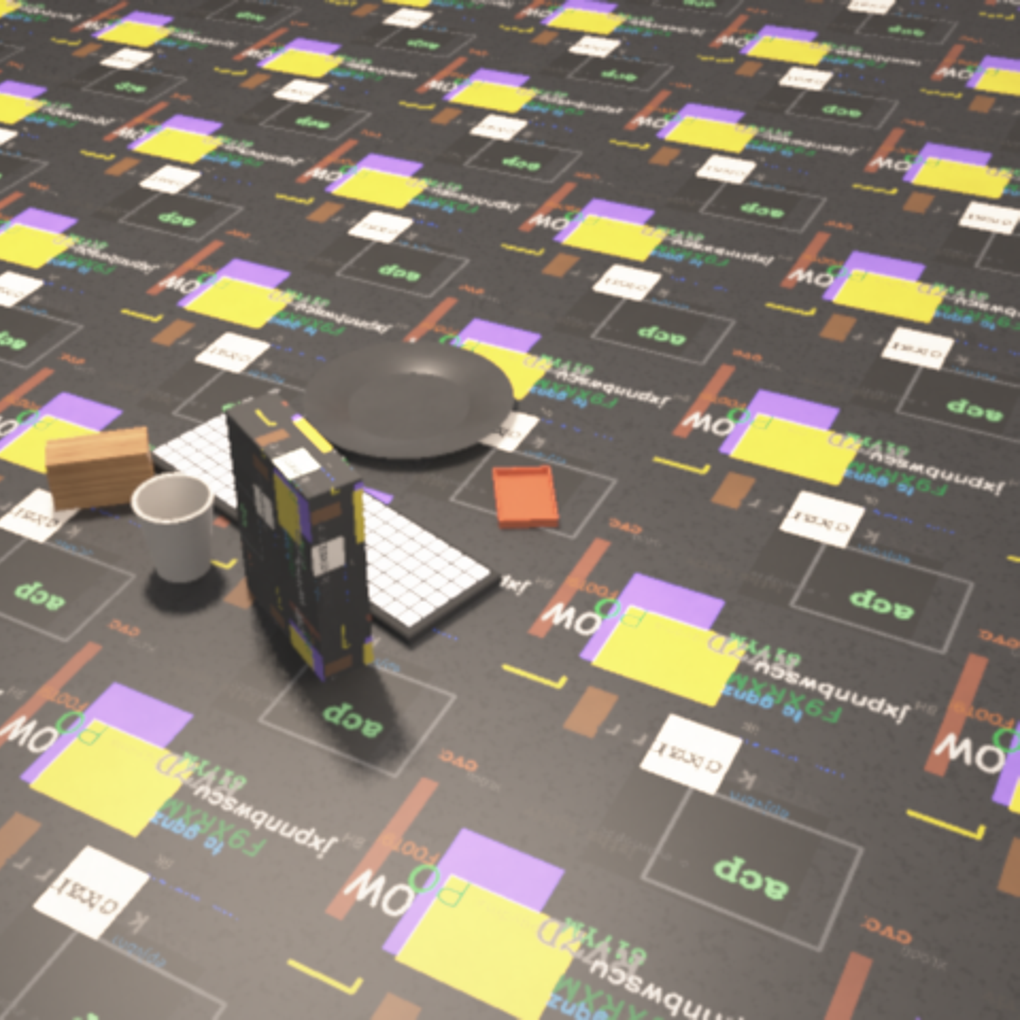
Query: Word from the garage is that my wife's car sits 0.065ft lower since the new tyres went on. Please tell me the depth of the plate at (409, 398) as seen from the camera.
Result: The depth is 5.8ft.
